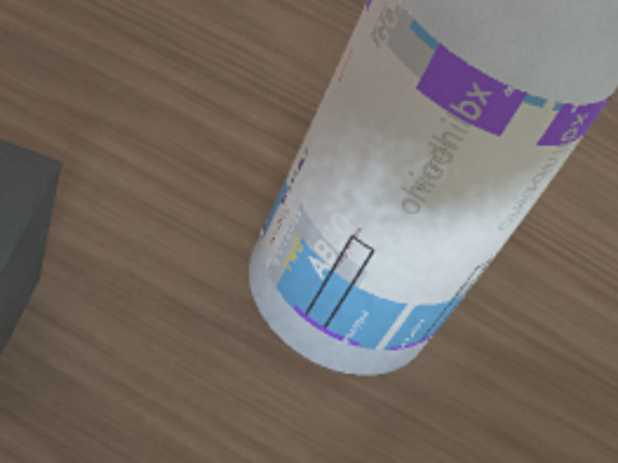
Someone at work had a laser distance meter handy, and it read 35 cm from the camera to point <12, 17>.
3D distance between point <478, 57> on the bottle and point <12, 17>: 22.4 cm
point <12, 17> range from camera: 35 cm
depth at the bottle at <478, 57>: 20.2 cm
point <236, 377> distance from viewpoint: 27.4 cm
